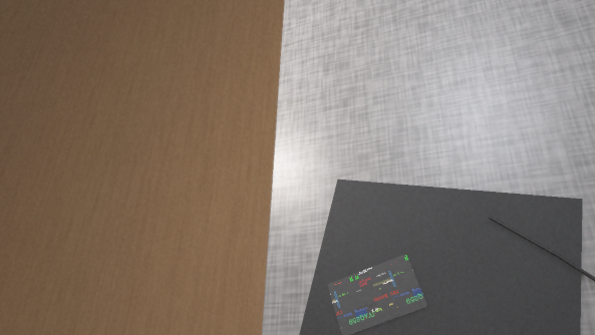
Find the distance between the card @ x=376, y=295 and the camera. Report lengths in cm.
about 43cm
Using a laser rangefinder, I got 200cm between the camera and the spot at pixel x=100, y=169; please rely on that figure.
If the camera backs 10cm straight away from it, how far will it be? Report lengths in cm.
210cm
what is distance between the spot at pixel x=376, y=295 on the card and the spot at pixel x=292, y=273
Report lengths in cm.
about 9cm
